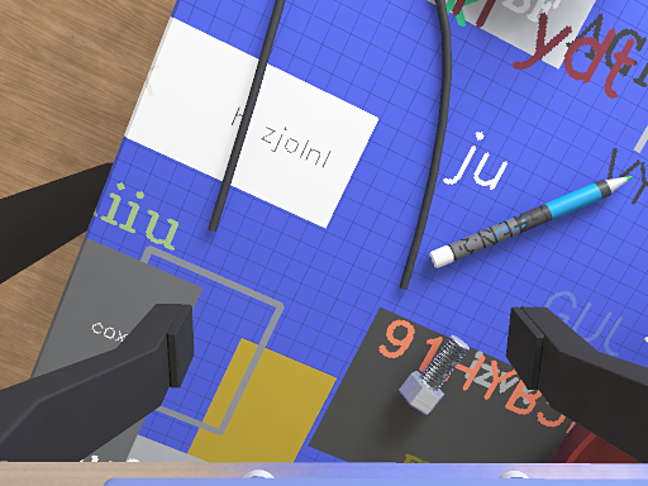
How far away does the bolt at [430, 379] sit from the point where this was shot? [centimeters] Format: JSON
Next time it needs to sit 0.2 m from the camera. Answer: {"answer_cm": 30.2}
